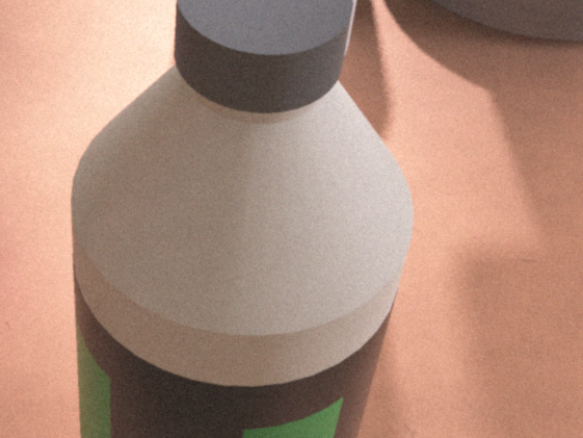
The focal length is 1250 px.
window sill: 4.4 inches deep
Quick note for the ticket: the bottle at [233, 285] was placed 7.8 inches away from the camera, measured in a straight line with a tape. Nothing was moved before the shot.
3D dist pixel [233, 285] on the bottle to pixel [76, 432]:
4.7 inches
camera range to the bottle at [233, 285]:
7.8 inches
